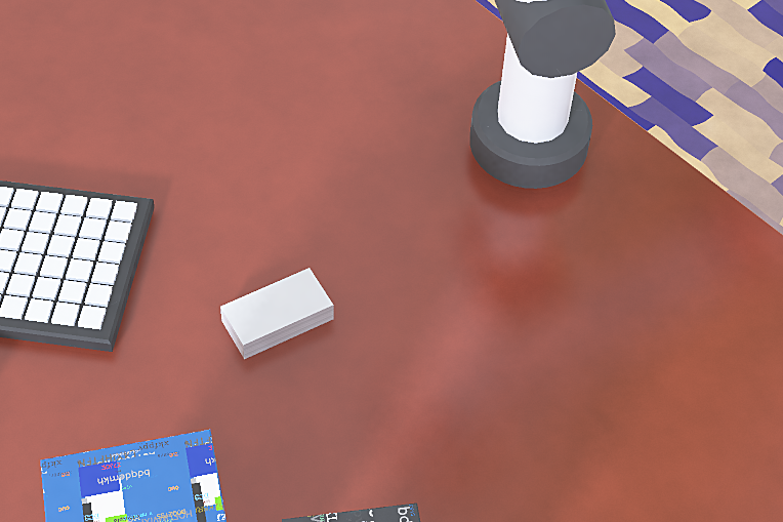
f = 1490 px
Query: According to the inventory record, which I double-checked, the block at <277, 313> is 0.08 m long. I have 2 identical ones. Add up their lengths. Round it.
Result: 0.16 m.
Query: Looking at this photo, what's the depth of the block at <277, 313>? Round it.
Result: 1.13 m.
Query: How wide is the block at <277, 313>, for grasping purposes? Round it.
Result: 0.04 m.
